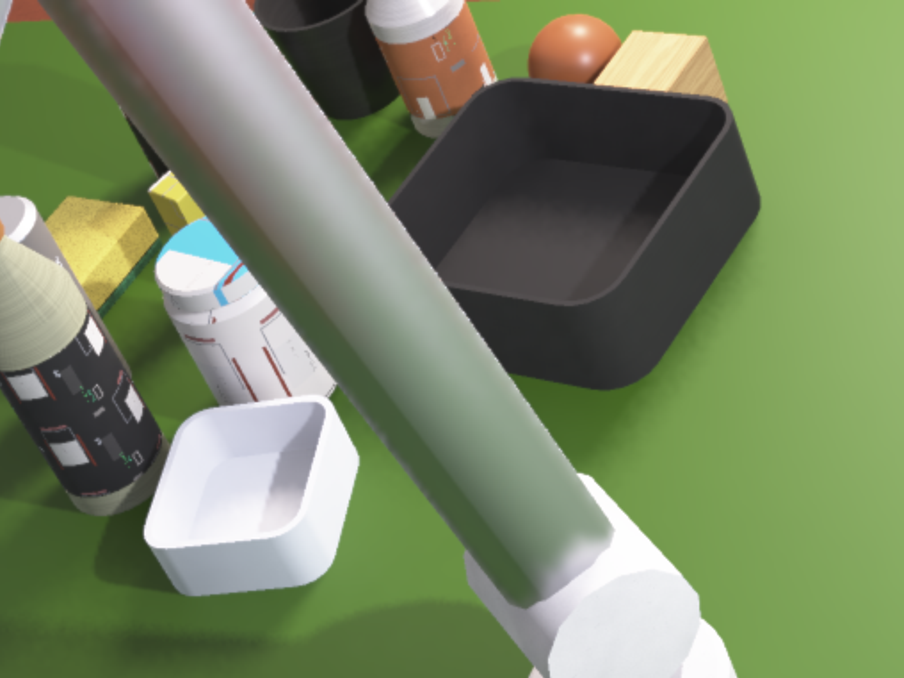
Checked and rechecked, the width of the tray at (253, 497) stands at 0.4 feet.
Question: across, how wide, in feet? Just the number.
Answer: 0.4

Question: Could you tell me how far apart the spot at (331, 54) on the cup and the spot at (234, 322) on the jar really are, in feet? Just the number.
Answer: 1

